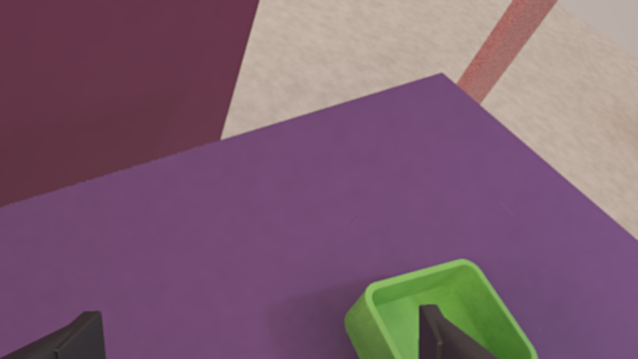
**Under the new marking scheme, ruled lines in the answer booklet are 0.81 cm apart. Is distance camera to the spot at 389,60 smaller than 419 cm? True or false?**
true

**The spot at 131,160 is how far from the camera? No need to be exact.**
87 cm

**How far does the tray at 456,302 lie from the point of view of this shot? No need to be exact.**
35 cm

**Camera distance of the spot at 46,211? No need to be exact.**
29 cm

